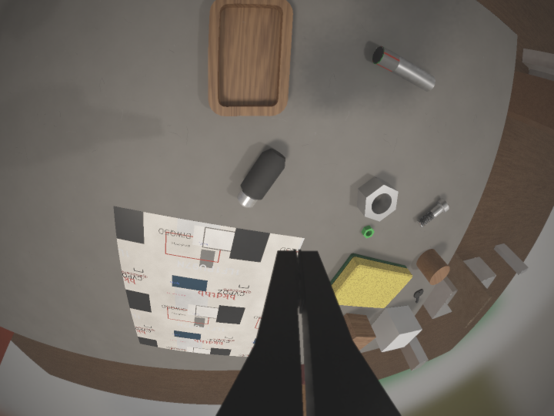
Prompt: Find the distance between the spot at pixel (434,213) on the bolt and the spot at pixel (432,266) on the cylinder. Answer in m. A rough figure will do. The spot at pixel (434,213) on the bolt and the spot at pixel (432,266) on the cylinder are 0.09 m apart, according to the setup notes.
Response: 0.09 m.

